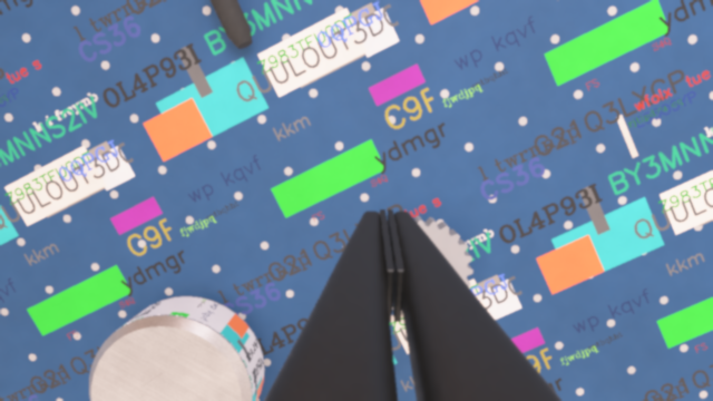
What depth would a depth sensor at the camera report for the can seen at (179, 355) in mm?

212

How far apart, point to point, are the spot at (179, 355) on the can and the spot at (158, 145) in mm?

112

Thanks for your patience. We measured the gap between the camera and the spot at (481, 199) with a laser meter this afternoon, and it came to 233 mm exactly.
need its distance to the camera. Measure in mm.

233

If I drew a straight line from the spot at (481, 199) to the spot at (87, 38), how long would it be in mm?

229

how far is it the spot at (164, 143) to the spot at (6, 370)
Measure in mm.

170

